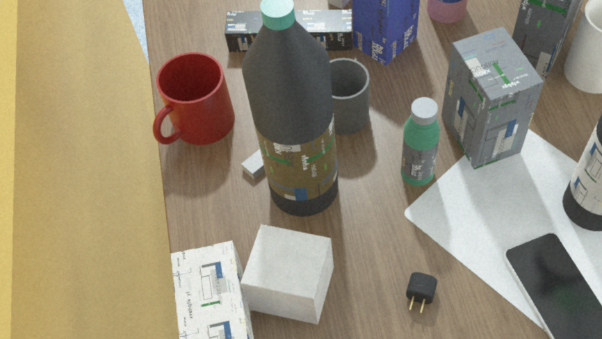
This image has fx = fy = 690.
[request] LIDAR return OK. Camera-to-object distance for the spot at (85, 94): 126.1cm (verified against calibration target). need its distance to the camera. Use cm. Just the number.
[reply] 126.1
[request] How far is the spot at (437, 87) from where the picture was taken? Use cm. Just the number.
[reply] 114.8
